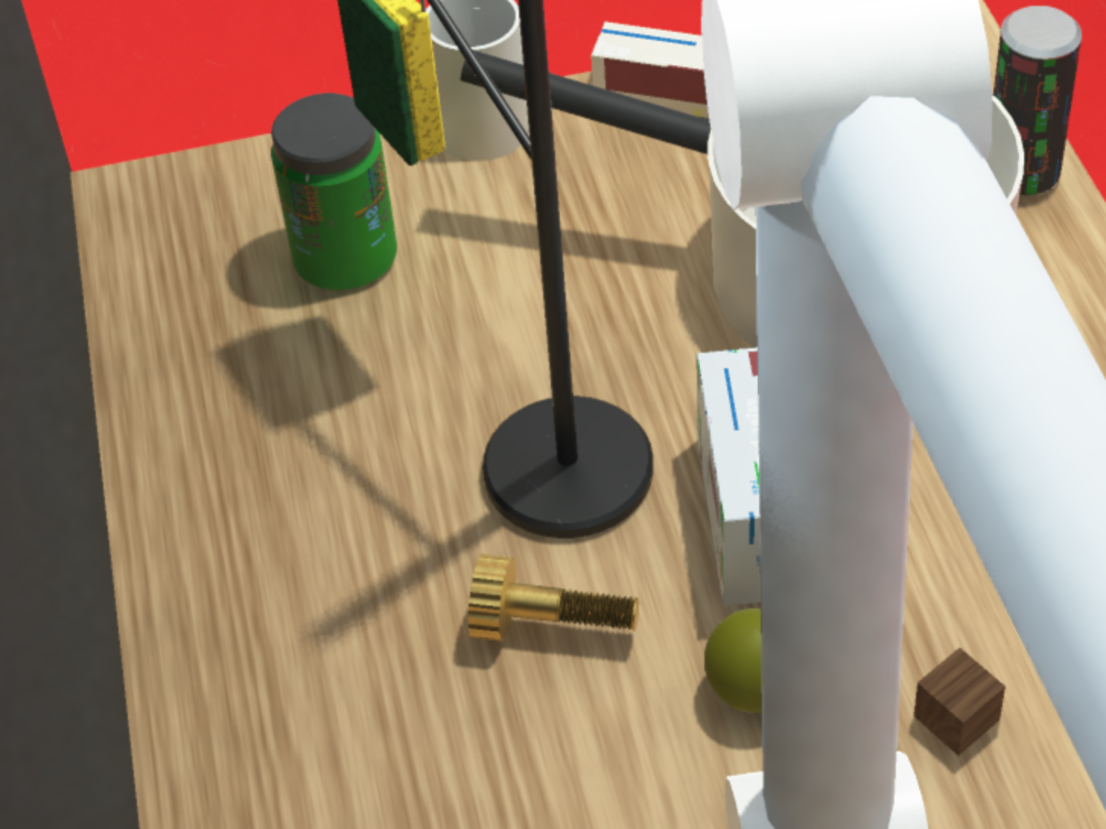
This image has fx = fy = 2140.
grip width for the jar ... 0.07 m
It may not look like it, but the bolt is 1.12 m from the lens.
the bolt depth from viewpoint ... 1.12 m
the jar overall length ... 0.12 m
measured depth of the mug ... 1.37 m
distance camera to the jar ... 1.26 m
